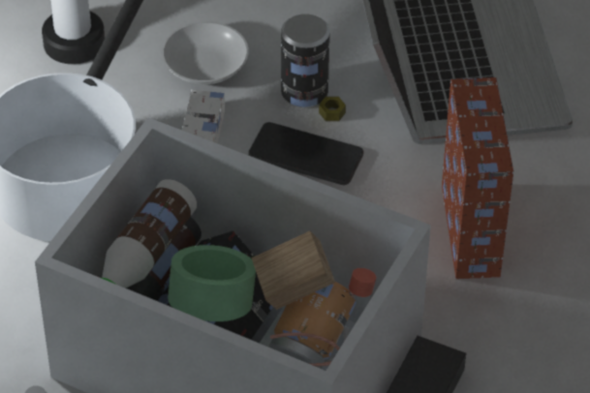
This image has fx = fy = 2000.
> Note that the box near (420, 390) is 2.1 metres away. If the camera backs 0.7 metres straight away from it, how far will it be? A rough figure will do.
2.8 metres
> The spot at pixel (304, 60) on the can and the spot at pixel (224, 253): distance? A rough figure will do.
About 0.4 metres
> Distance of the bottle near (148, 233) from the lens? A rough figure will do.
About 2.1 metres
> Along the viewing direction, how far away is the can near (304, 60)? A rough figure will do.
About 2.4 metres
